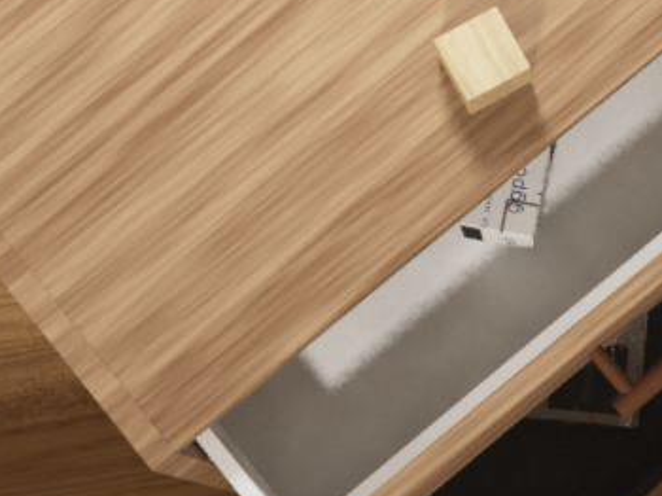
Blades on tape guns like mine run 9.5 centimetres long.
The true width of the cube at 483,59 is 3.4 centimetres.
